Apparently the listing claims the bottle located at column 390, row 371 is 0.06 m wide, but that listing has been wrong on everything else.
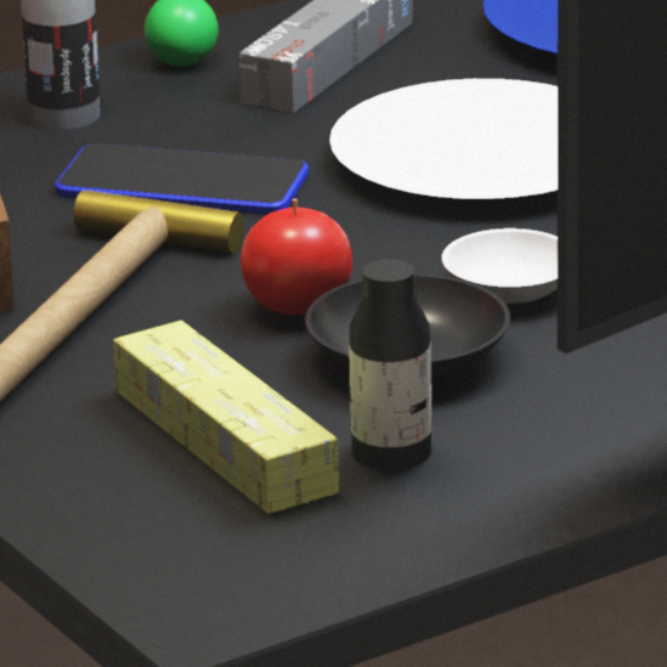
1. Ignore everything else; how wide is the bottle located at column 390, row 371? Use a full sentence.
In reality, the bottle located at column 390, row 371 is 0.05 m wide.
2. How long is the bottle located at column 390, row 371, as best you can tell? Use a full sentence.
The longest visible dimension of the bottle located at column 390, row 371 is 0.12 m.
